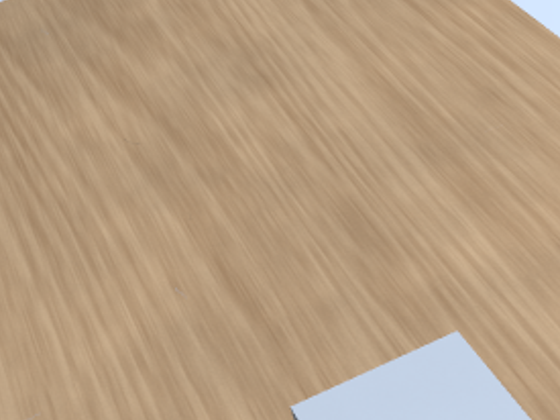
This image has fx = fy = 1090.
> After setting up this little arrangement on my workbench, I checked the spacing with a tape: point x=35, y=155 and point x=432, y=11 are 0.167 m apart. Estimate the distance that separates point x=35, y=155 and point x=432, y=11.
0.167 m
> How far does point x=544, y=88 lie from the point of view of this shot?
0.392 m
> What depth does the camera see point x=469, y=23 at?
0.432 m
